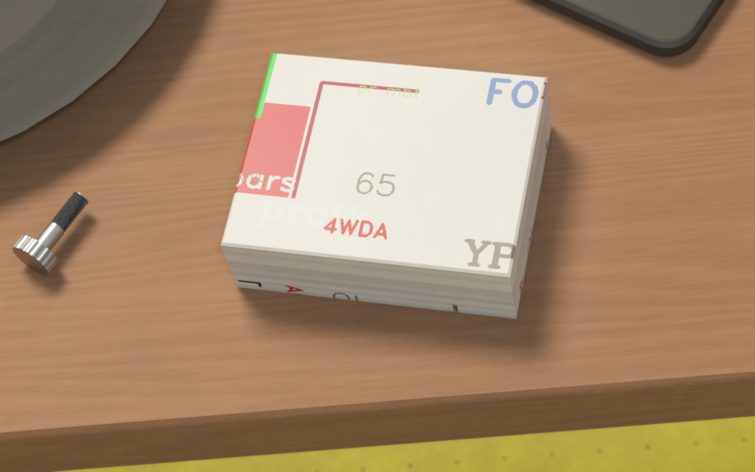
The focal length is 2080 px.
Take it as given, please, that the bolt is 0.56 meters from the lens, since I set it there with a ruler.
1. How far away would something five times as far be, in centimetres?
280 centimetres
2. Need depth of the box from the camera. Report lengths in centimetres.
53.6 centimetres
